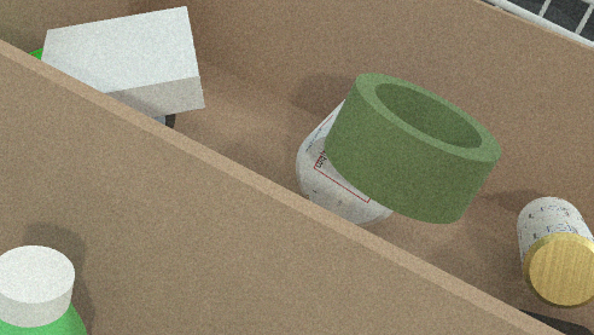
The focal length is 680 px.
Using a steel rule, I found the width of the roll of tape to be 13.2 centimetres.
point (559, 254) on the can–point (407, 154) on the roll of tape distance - 19.6 centimetres.
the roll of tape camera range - 53.2 centimetres.
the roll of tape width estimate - 13.2 centimetres.
